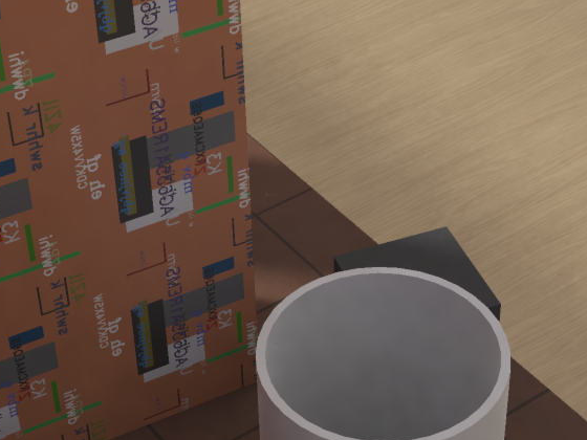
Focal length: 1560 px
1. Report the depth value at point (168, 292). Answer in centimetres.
The camera is 55.3 cm from point (168, 292).
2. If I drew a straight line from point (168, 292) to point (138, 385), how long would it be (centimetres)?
4.2 cm
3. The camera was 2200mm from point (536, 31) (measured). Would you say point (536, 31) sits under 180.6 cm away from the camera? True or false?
False.
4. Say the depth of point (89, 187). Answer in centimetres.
It's 51.9 cm away.
